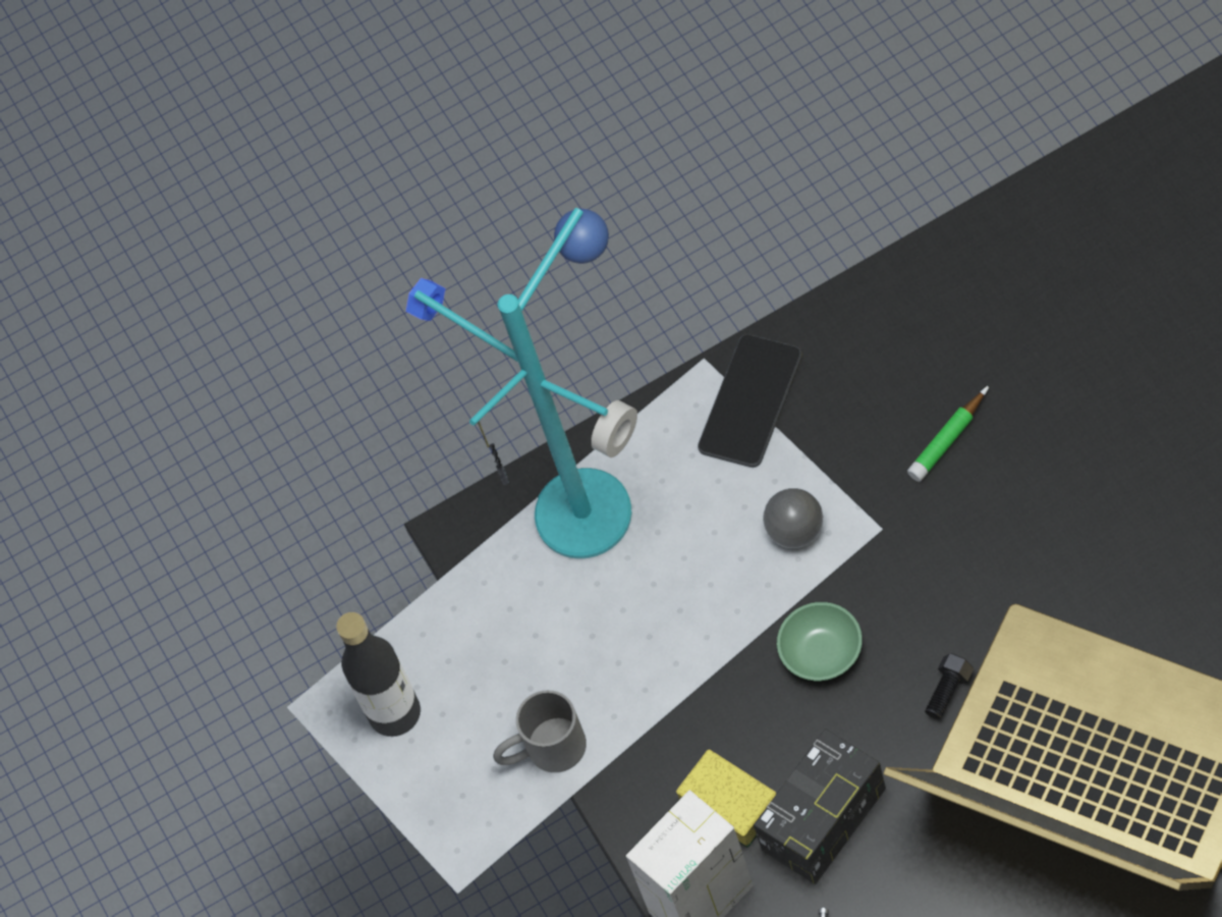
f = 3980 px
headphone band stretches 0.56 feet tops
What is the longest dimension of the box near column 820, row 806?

0.5 feet

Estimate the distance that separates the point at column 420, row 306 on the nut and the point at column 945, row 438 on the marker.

2.1 feet

